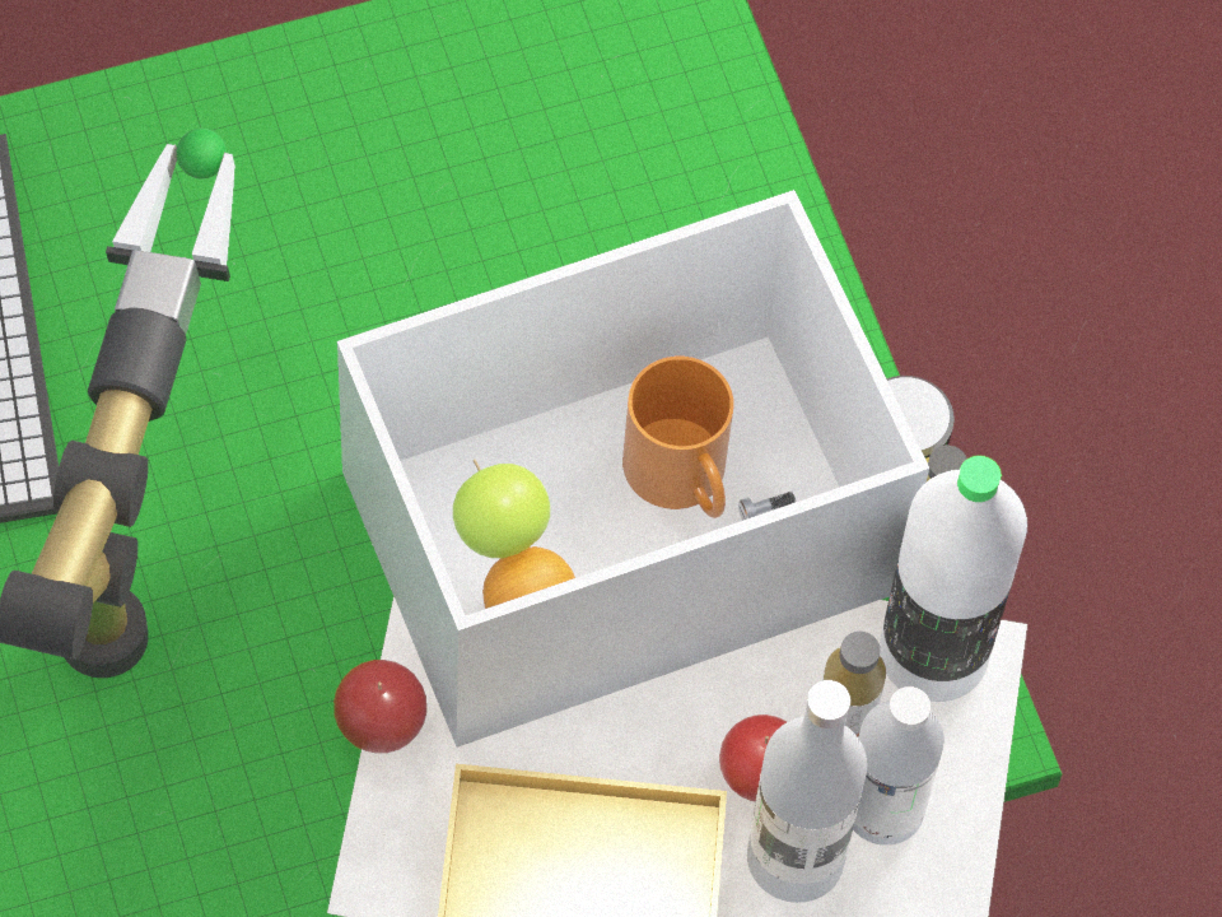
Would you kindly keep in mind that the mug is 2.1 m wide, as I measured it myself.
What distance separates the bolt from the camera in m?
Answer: 3.36 m
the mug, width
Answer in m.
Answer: I think there's been a mix-up: it looks like 0.08 m, not 2.1 m.
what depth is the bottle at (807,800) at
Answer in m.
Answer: 3.06 m
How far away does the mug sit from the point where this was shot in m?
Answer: 3.41 m
